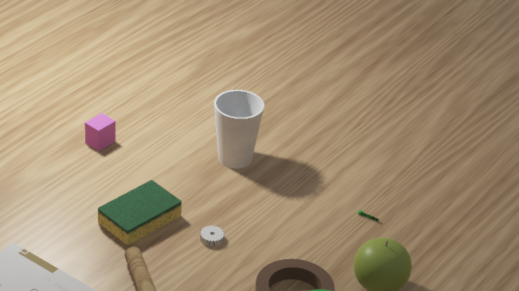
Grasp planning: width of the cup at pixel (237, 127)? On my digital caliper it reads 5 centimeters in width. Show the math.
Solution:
Actual size = 5.0 cm (given)
So the width is 5.0 cm.
